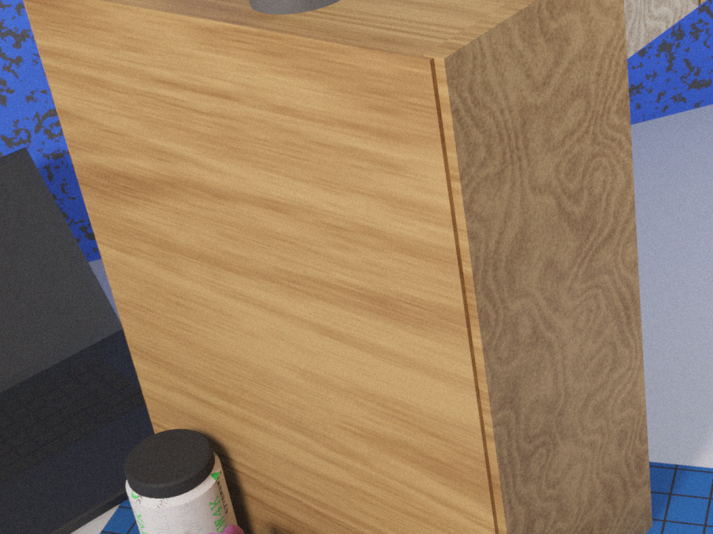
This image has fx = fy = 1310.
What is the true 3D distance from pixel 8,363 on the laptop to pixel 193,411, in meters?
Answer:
0.353 m
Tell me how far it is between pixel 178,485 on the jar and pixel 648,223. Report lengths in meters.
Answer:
0.659 m
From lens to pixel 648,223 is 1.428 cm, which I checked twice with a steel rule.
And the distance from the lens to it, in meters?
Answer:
About 1.428 m, going by the photo. Is 1.428 cm a typo?
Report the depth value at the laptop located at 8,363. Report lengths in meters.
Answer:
1.333 m
